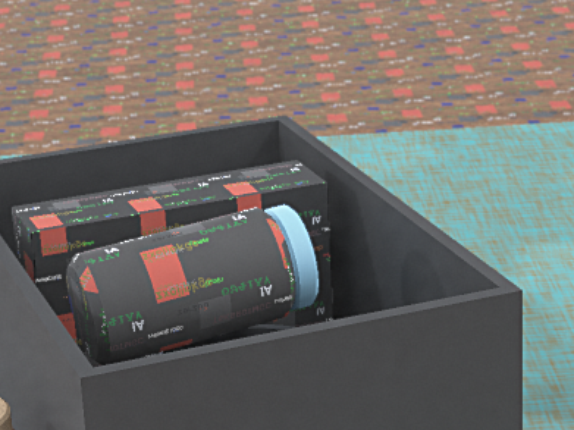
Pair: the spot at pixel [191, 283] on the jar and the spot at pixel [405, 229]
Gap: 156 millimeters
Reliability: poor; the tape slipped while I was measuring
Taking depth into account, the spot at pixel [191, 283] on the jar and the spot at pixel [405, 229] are 157 millimeters apart.
